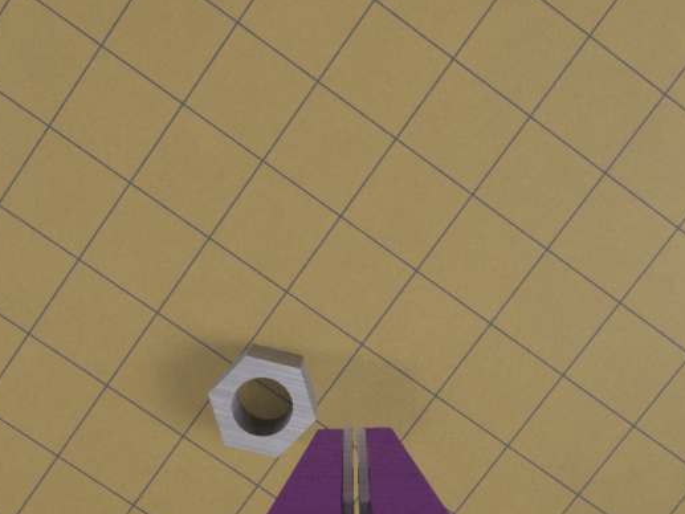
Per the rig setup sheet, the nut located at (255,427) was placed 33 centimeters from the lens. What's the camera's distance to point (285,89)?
~32.2 centimeters
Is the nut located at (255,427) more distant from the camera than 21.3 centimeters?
Yes
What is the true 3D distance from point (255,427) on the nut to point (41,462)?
~9.7 centimeters
